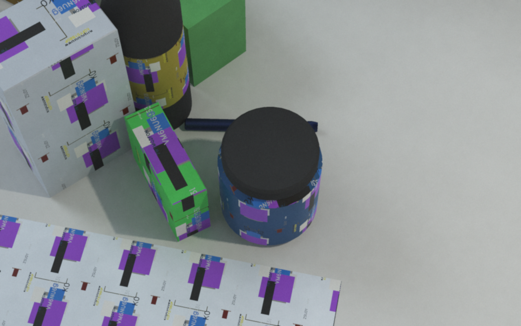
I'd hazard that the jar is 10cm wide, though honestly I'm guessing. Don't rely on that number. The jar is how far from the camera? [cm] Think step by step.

True span ~ 7.6 cm
Opposite edges: (218, 176), (320, 176)
Span in pixels = 320 - 218 = 102 px
Focal length ~ 960 px
Depth = focal length * true span / span in pixels = 960 * 7.6 / 102 = 71.5 cm
